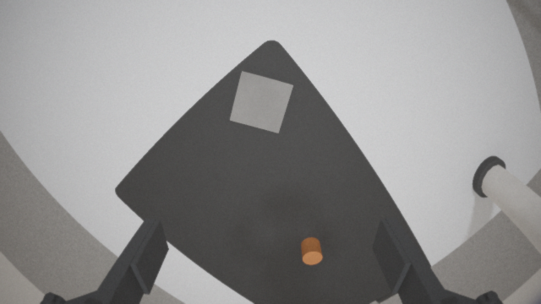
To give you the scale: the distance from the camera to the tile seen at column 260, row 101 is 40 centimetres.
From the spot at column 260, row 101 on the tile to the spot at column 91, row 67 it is 33 centimetres.
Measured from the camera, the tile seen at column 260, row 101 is 40 centimetres away.
